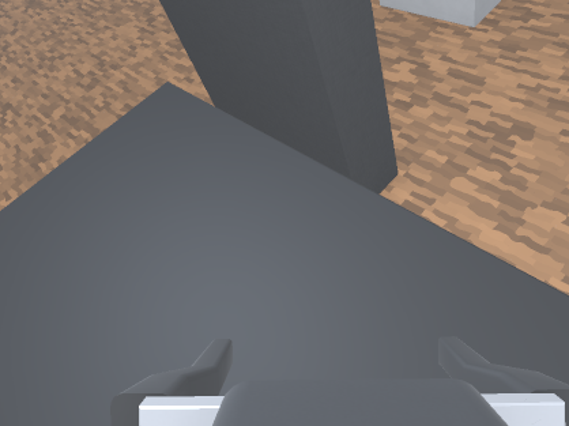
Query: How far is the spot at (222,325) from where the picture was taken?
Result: 11.4 inches
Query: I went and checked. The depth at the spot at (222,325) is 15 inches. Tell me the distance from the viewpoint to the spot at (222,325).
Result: 15 inches
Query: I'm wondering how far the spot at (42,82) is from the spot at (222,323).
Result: 139.6 inches
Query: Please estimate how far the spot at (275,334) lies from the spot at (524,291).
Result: 7.2 inches
